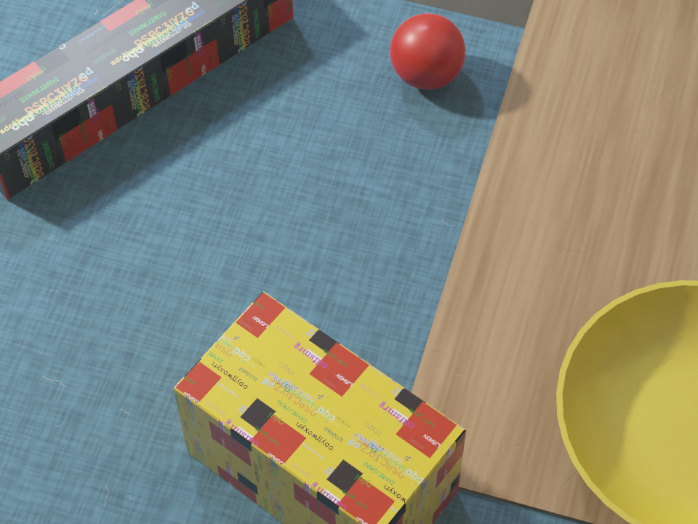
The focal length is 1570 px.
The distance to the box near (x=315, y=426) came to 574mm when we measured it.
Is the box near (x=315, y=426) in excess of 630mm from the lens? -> no
